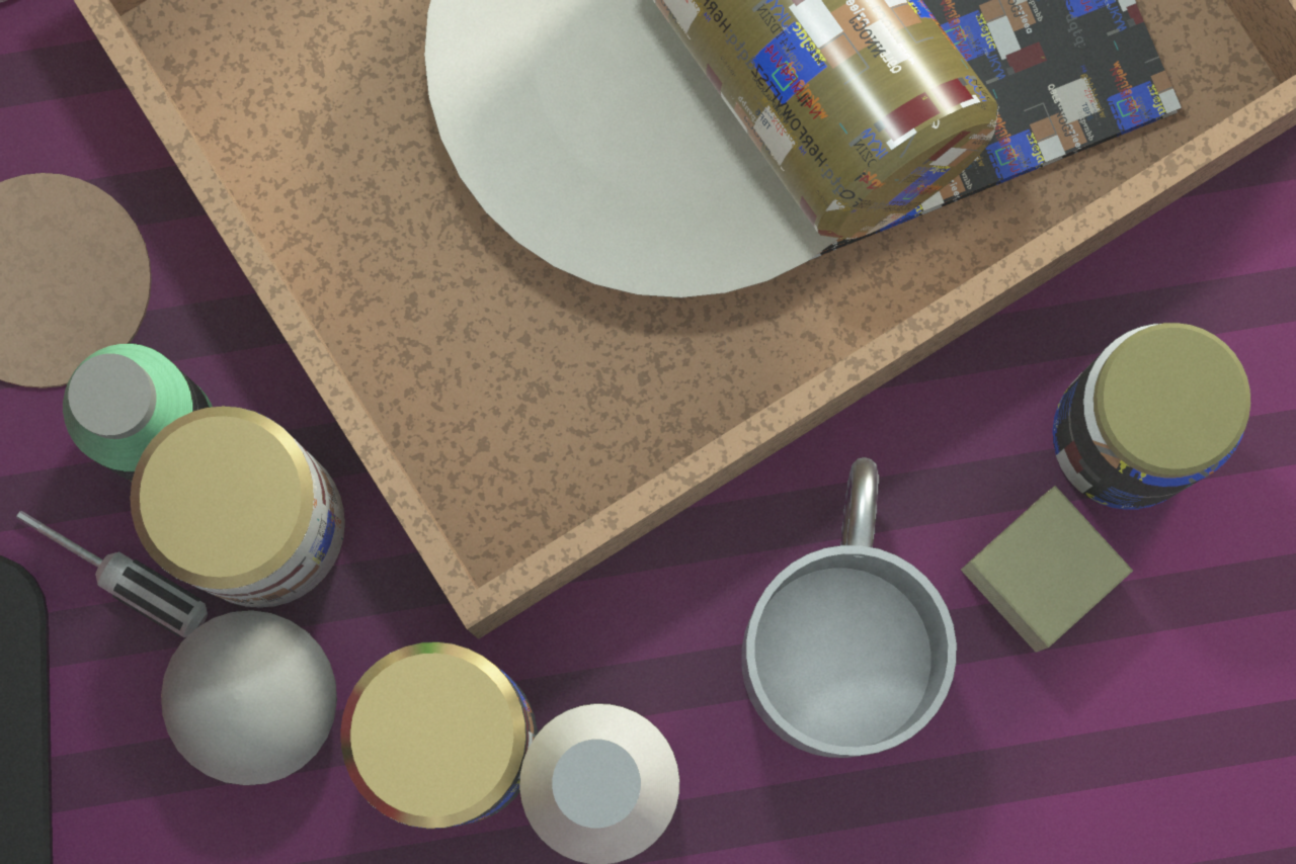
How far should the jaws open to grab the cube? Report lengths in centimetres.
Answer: 4.9 centimetres
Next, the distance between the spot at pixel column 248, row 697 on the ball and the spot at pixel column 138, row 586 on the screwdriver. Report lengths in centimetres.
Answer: 8.4 centimetres
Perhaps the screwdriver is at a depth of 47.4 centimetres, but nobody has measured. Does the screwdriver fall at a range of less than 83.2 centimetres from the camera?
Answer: No
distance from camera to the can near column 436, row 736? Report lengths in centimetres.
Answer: 114.1 centimetres
